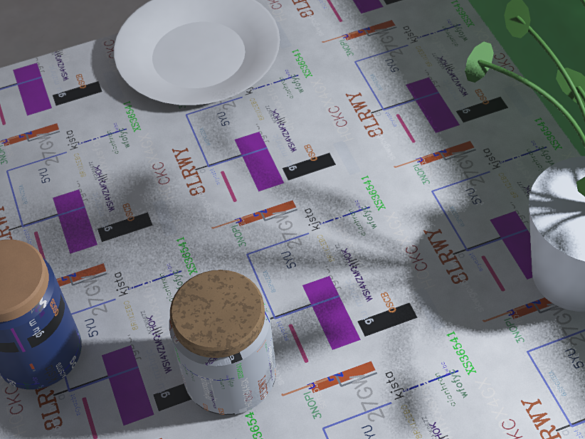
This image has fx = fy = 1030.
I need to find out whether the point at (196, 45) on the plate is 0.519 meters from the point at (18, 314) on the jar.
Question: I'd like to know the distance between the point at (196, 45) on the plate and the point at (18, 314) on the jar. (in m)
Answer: 0.437 meters

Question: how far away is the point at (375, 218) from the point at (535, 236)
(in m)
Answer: 0.176 meters

